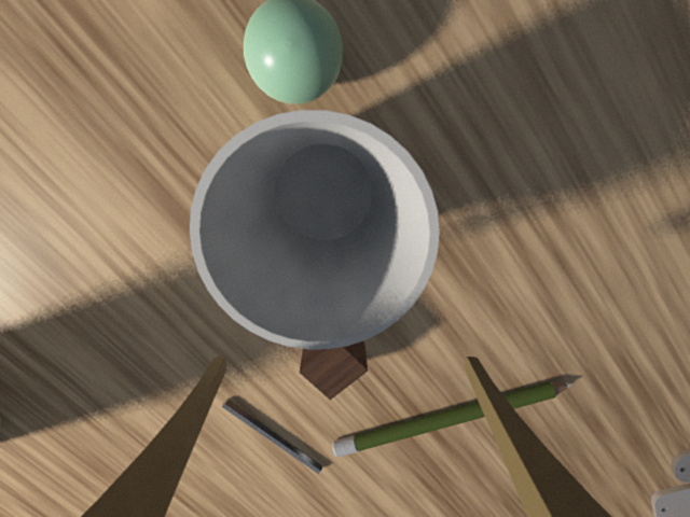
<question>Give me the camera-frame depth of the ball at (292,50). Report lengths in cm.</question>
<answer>14.9 centimeters.</answer>
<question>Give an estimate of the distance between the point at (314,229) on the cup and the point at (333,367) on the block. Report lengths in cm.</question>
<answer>7 centimeters.</answer>
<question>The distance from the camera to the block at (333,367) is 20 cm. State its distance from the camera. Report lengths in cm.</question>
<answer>20 centimeters.</answer>
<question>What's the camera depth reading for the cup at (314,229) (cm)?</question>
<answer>20 centimeters.</answer>
